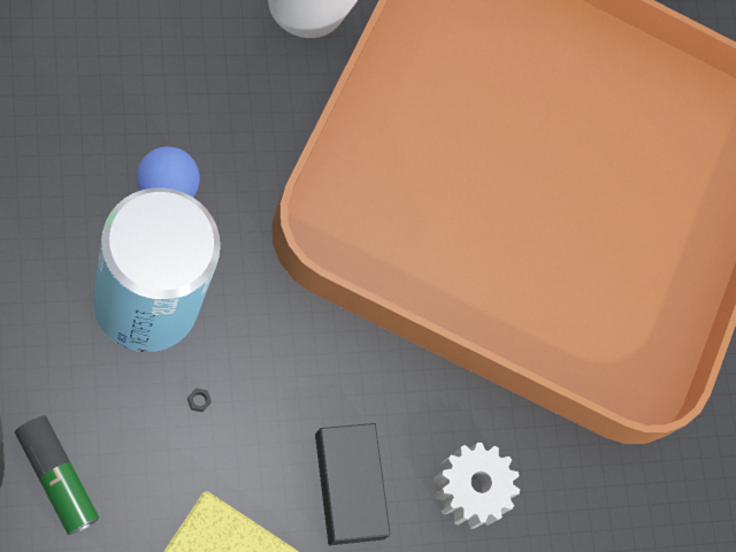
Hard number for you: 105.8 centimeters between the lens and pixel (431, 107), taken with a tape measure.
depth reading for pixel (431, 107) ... 105.8 centimeters.
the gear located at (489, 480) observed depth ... 96.9 centimeters.
